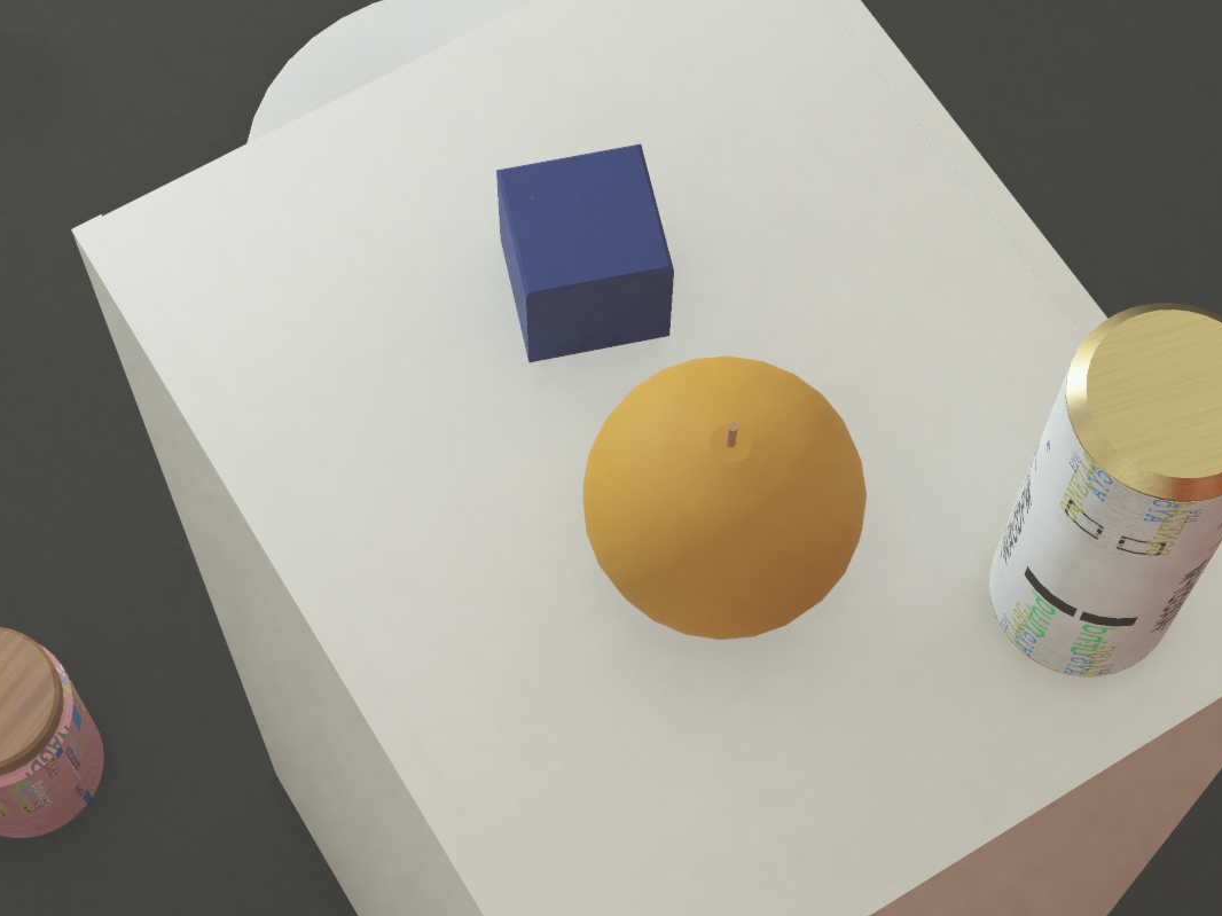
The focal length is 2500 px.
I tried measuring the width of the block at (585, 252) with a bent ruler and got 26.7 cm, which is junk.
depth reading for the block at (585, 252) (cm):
71.8
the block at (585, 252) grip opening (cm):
4.6
